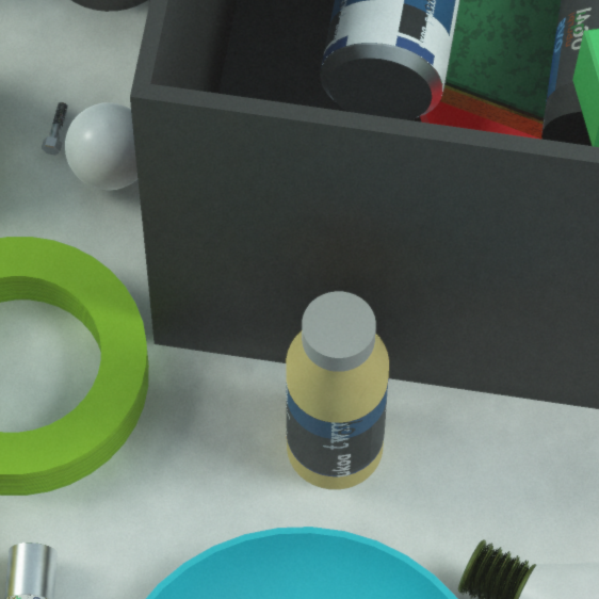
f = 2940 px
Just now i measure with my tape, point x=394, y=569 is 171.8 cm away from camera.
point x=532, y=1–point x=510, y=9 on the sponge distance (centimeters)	1.5
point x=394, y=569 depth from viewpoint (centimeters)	171.8
